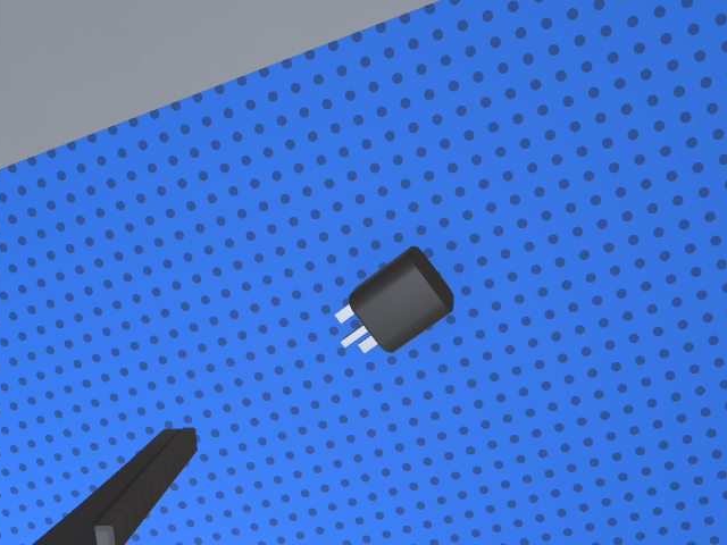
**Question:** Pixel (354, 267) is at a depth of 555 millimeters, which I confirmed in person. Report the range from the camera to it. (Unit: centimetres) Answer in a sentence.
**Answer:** The answer is 55.5 cm.

